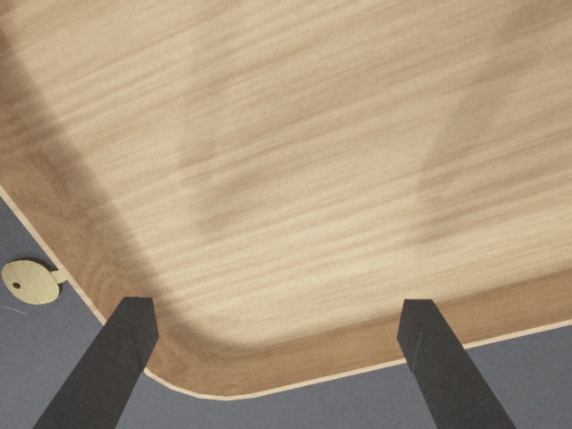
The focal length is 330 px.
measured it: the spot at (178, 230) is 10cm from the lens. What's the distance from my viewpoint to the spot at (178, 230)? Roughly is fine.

The depth is 10cm.

